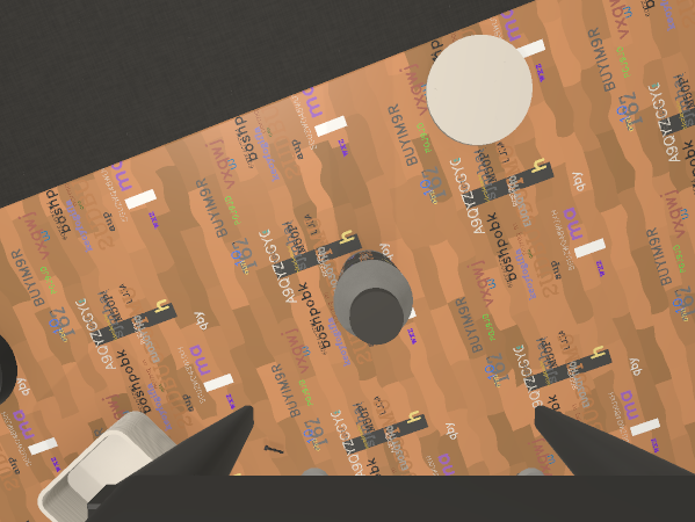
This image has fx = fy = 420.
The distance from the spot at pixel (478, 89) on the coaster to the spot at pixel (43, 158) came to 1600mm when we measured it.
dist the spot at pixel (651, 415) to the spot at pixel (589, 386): 74mm
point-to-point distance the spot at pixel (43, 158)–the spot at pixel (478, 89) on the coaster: 1600mm
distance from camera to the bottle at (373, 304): 254mm
